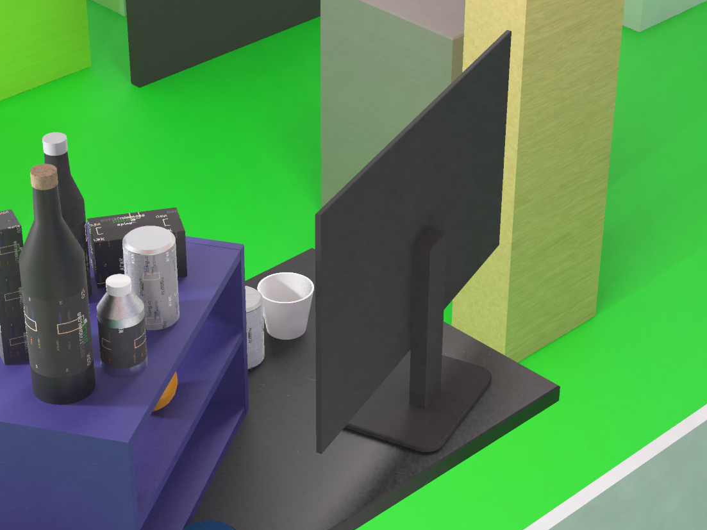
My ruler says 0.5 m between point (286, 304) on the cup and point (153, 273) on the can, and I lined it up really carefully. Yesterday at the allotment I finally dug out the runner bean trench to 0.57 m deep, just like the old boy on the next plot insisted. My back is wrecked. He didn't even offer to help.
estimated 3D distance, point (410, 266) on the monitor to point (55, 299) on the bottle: 0.58 m.
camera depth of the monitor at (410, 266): 2.51 m.
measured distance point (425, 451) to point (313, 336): 0.33 m.
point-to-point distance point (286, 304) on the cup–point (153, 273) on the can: 0.5 m.
